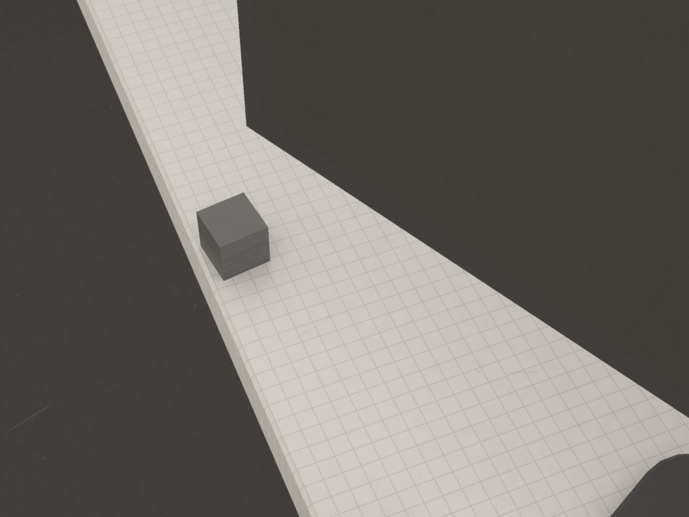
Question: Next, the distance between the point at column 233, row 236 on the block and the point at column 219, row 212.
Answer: Roughly 1.6 cm.

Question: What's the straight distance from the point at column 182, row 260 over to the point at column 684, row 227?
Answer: Roughly 120.3 cm.

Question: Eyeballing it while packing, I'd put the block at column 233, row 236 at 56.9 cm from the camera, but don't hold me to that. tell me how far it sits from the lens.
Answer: Roughly 54.6 cm.

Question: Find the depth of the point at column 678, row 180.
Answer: Roughly 29 cm.

